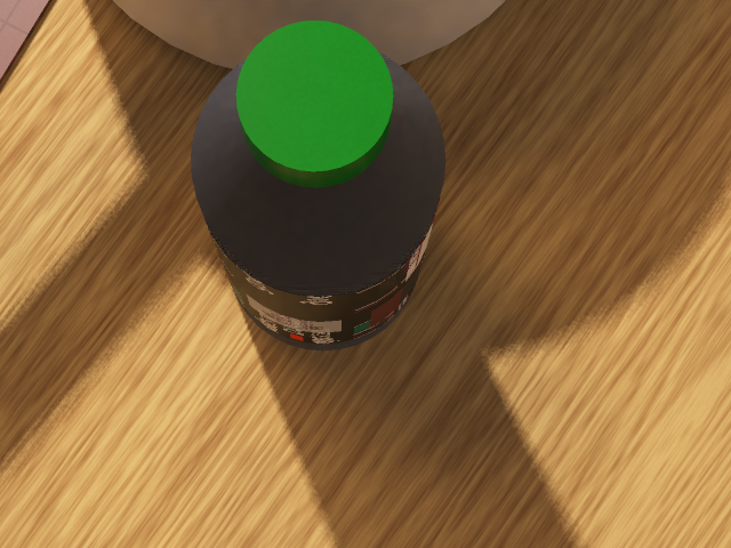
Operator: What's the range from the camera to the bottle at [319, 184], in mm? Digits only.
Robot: 307
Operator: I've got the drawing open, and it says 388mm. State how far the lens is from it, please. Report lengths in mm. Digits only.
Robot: 388
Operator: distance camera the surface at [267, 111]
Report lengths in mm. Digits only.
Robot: 377
